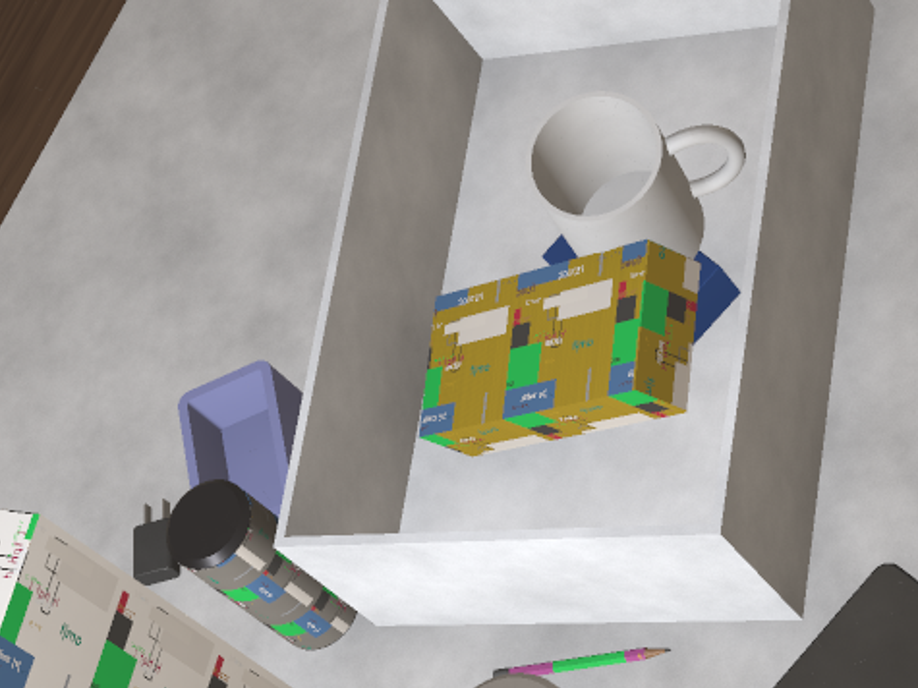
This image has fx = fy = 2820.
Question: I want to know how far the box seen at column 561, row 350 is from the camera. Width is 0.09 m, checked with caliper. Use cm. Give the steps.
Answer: Real span ≈ 9.0 cm (from the question)
Endpoints: (543, 267), (577, 433)
Span in the image = √((577 − 543)² + (433 − 267)²) = 169 px
Depth = focal length × real span / span in the image = 2820 × 9.0 / 169 = 150.2 cm
